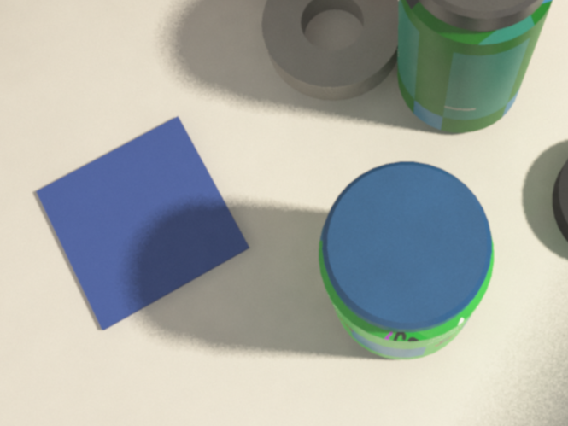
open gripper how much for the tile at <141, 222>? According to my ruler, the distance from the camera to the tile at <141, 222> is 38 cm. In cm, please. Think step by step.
Distance = 38.0 cm, as given
Opposite edges: (69, 261), (213, 183)
Size in the image = √((213 - 69)² + (261 - 183)²) = 164 px
Focal length ≈ 910 px
True size = distance · size in the image / focal length = 38.0 · 164 / 910 = 6.8 cm
